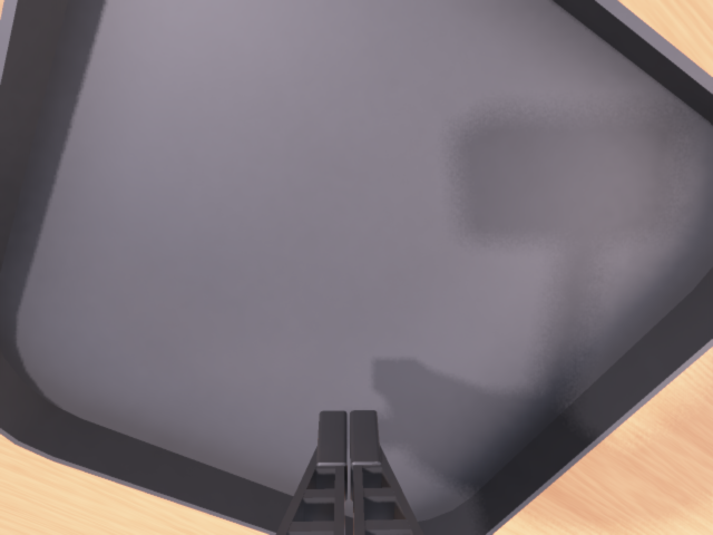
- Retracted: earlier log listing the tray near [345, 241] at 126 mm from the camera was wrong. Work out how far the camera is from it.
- Depth: 165 mm.
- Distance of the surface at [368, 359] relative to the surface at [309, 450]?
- About 62 mm, straight-line.
